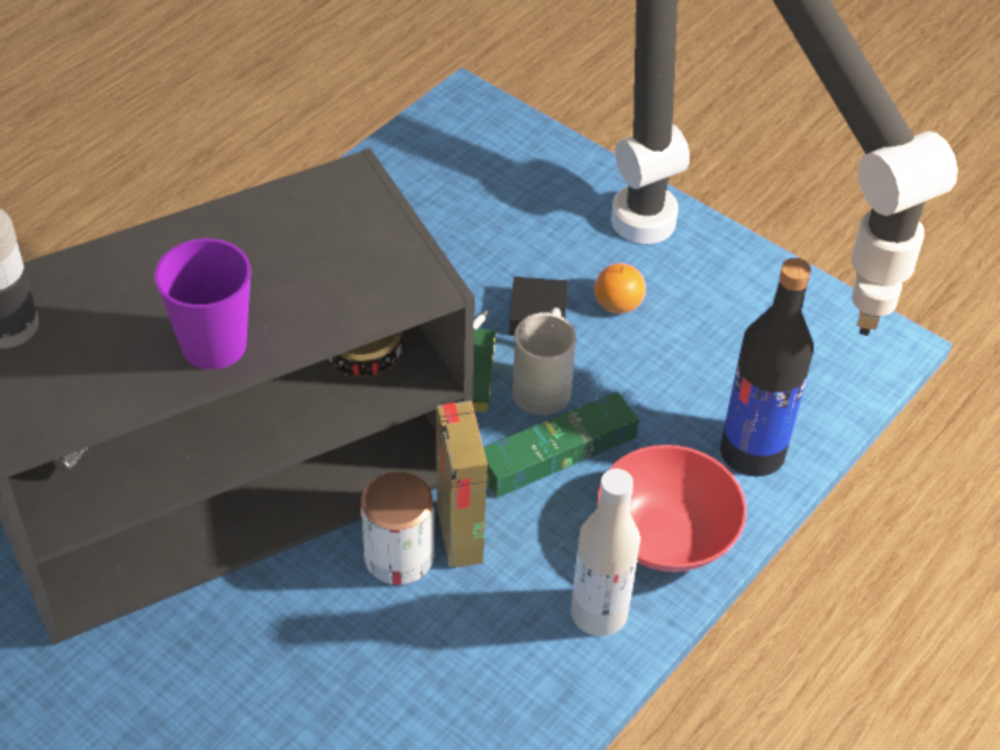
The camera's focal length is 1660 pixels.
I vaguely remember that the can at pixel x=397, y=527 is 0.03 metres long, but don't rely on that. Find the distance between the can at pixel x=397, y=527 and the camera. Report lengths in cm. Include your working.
Physical size: about 12.3 cm
Opposite edges: (396, 472), (396, 583)
Size in the image = 583 - 472 = 111 px
Distance = focal length * physical size / size in the image = 1660 * 12.3 / 111 = 183.9 cm
